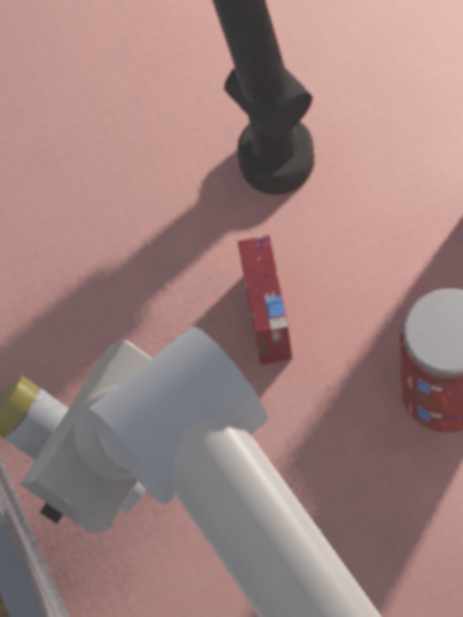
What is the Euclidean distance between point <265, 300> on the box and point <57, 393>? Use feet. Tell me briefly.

The direct distance between point <265, 300> on the box and point <57, 393> works out to 0.7ft.

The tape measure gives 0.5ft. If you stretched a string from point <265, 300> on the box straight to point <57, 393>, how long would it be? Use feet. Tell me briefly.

As the crow flies, point <265, 300> on the box to point <57, 393> is 0.5ft.

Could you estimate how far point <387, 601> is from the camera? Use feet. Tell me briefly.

In camera coordinates, point <387, 601> has a depth of 4.5ft.

